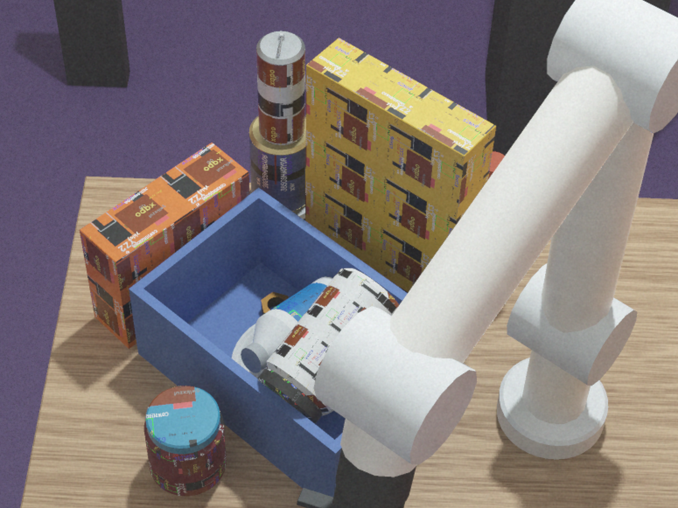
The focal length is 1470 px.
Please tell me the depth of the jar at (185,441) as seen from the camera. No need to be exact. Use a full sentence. In camera coordinates, the jar at (185,441) has a depth of 5 ft.
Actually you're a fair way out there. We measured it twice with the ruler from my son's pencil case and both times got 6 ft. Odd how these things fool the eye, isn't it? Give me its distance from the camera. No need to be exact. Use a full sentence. The jar at (185,441) is at a depth of 6 ft.
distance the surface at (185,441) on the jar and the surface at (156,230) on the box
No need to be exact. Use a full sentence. The direct distance between the surface at (185,441) on the jar and the surface at (156,230) on the box works out to 1 ft.
